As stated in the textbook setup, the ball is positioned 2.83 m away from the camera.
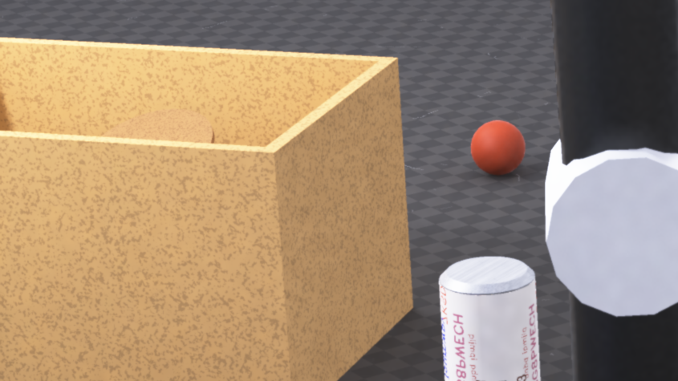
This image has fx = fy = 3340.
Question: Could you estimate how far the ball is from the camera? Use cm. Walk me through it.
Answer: Depth = 283.0 cm (as stated)
So the depth is 283.0 cm.
